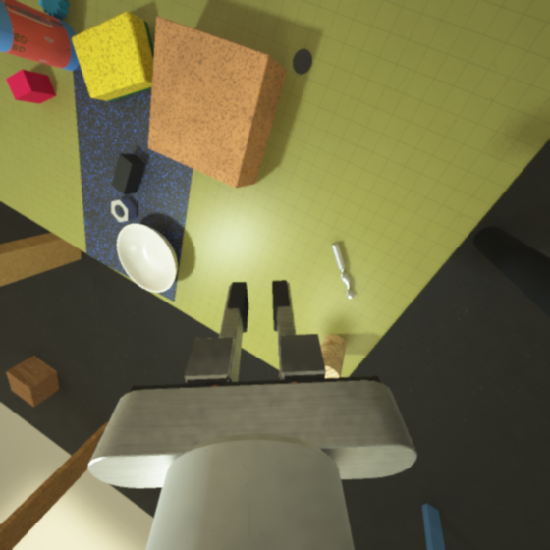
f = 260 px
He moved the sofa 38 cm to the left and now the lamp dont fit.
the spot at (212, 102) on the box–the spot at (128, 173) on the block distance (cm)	22
